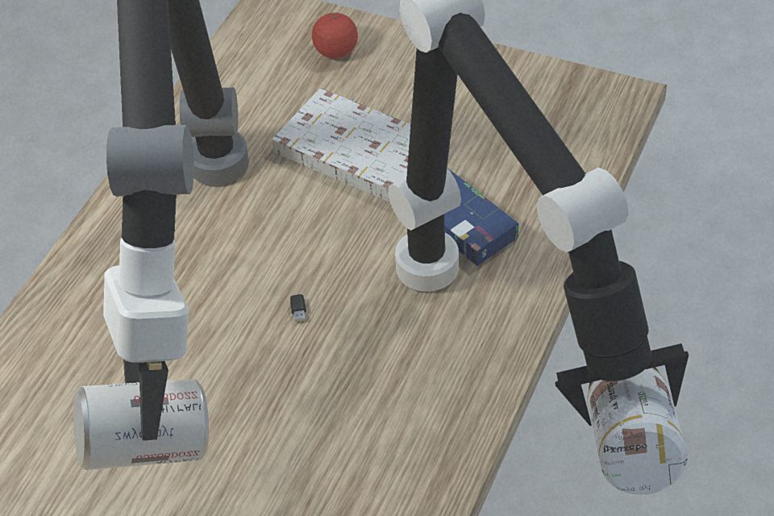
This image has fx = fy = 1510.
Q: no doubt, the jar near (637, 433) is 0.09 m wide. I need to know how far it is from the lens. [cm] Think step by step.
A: True span ≈ 9.0 cm (your figure)
Opposite edges: (596, 443), (678, 424)
Apparent span = √((678 - 596)² + (443 - 424)²) = 84 px
Distance = focal length × true span / apparent span = 1510 × 9.0 / 84 = 161.8 cm
